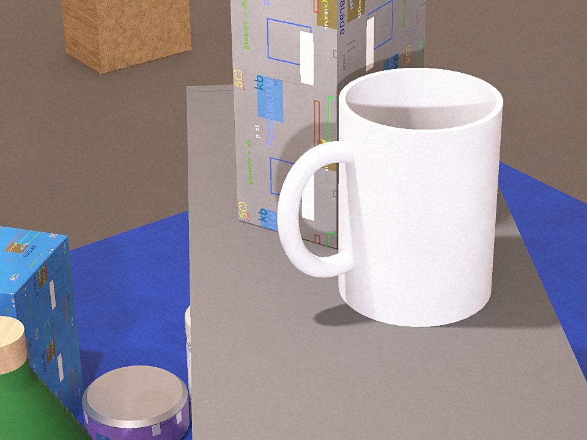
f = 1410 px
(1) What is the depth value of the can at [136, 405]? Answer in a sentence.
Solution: Measured from the camera, the can at [136, 405] is 44.1 inches away.
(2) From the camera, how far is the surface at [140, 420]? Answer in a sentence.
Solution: The distance from the camera to the surface at [140, 420] is 43.4 inches.
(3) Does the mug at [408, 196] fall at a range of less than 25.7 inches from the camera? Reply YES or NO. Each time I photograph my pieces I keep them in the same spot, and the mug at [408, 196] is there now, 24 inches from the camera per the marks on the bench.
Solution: YES.
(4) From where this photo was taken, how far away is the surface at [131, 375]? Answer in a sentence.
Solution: Seen from the camera, the surface at [131, 375] lies at a depth of 43.1 inches.
